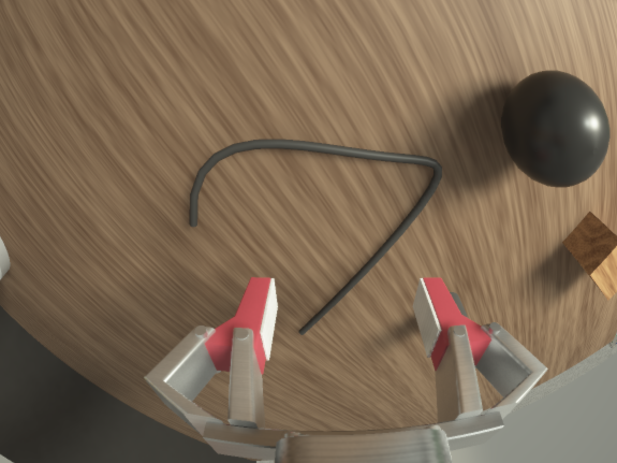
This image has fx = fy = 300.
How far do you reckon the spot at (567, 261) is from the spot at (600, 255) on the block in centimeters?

Approximately 5.2 centimeters

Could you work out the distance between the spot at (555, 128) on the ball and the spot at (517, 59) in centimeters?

Approximately 5.8 centimeters

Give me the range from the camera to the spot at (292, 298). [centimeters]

Approximately 21.7 centimeters

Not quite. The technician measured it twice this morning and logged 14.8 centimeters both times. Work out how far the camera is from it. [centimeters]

14.8 centimeters

